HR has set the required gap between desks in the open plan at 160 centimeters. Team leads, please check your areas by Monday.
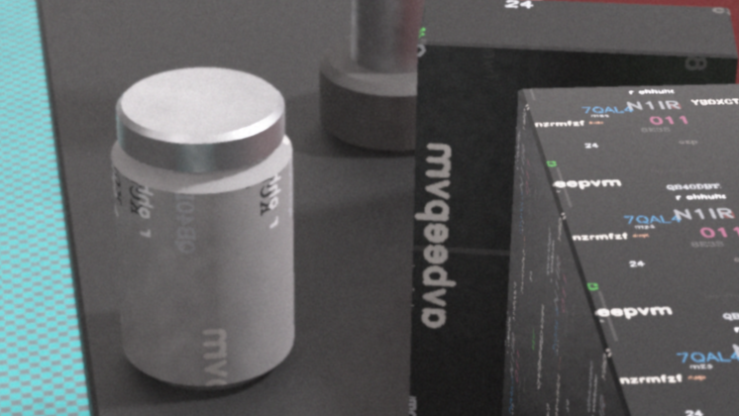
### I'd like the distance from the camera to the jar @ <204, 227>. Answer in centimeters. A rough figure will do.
67 centimeters

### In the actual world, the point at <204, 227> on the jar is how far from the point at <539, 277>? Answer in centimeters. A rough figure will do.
27 centimeters

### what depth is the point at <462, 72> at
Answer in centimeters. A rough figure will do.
56 centimeters

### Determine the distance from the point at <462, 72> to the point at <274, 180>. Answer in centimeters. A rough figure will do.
14 centimeters

